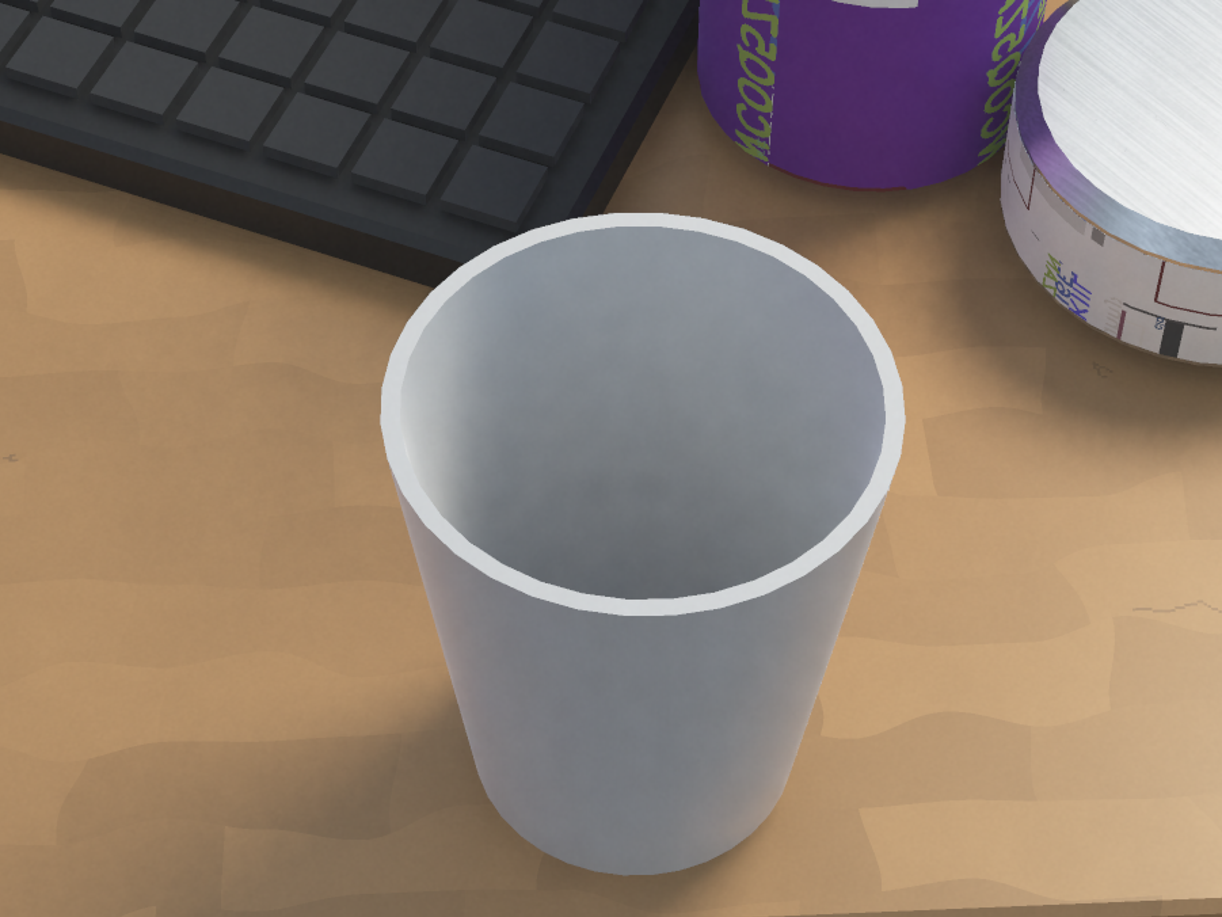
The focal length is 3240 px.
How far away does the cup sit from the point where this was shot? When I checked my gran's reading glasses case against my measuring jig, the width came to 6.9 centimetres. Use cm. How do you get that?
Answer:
Physical size: about 7.6 cm
Opposite edges: (429, 601), (896, 466)
Apparent size = sqrt((896 - 429)^2 + (601 - 466)^2) = 486 px
Distance = focal length * physical size / apparent size = 3240 * 7.6 / 486 = 50.7 cm
